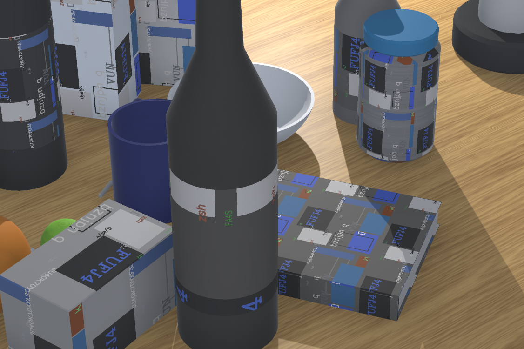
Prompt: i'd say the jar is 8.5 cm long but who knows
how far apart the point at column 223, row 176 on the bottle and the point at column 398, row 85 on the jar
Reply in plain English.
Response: Taking depth into account, the point at column 223, row 176 on the bottle and the point at column 398, row 85 on the jar are 29.9 cm apart.

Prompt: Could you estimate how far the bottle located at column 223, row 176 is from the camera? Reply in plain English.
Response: The distance between the lens and the bottle located at column 223, row 176 is 88.4 cm.

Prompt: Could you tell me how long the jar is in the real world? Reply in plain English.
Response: The true length of the jar, not its pixel size, is 13.7 cm.

